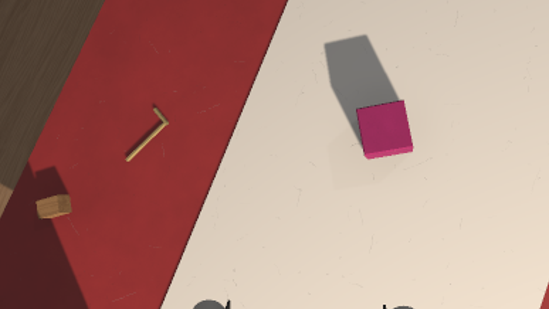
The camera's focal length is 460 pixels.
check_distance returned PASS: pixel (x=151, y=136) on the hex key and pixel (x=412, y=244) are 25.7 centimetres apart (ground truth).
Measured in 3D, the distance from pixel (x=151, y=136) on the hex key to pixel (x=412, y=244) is 25.7 centimetres.
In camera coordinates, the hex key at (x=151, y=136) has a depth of 44.9 centimetres.
